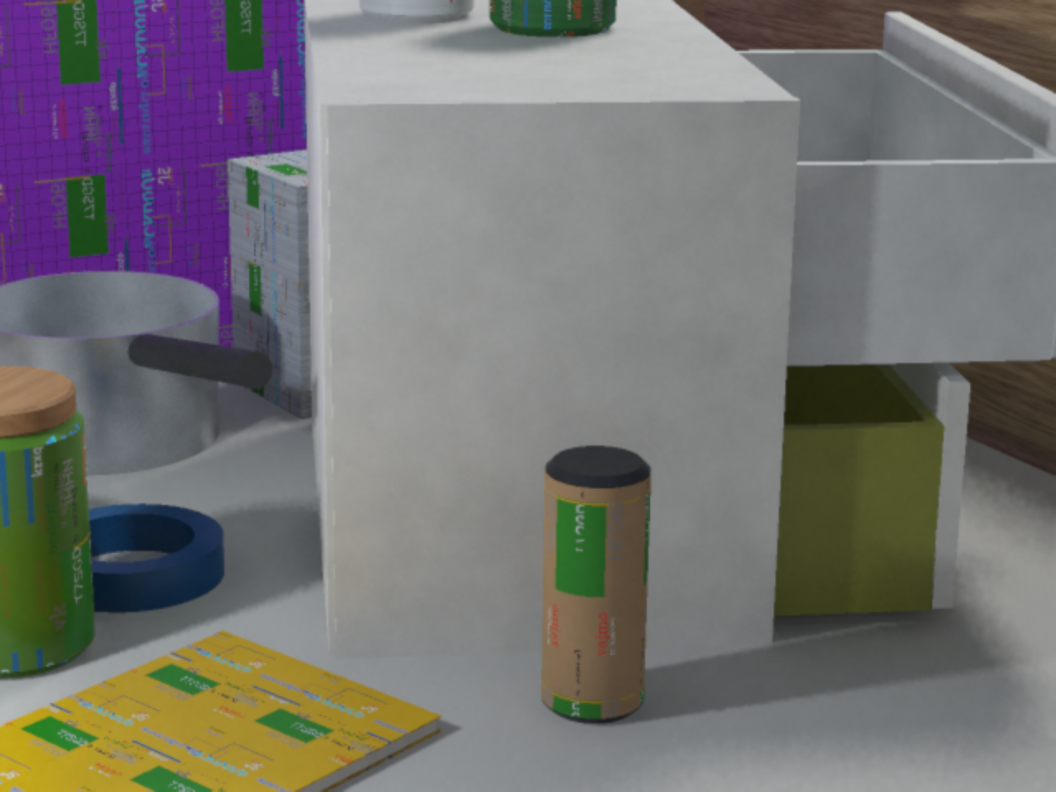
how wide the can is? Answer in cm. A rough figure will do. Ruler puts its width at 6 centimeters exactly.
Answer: 6 centimeters.
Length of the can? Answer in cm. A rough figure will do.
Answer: 16 centimeters.
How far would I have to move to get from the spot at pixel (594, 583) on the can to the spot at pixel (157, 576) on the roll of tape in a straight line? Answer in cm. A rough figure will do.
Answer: 33 centimeters.
